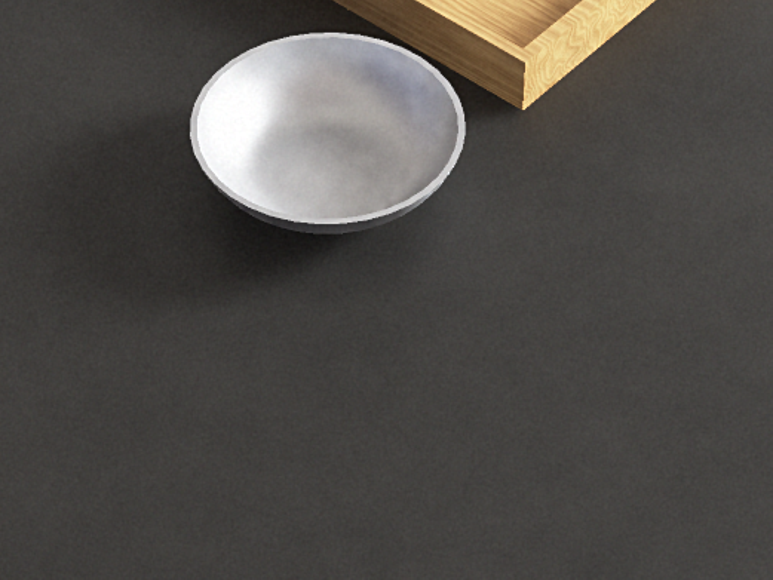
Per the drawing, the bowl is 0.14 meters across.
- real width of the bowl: 0.14 meters.
